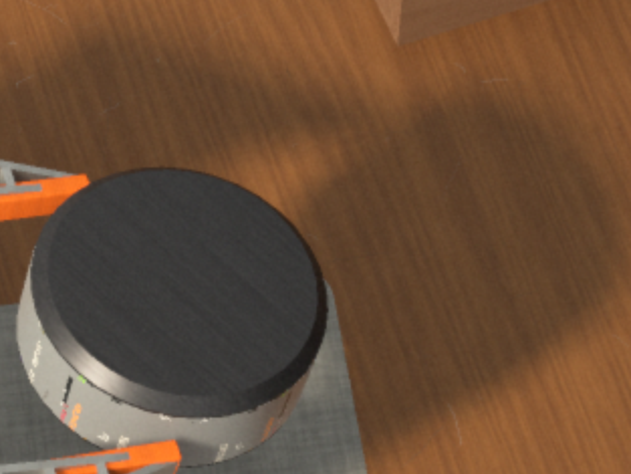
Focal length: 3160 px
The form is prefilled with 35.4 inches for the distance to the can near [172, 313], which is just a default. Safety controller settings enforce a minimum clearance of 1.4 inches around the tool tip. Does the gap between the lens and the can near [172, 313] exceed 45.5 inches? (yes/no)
no
